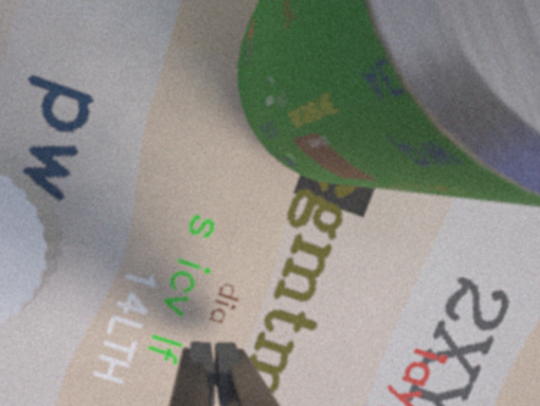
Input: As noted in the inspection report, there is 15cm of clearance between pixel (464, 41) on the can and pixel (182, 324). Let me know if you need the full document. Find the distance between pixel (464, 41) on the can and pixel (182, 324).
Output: 15cm
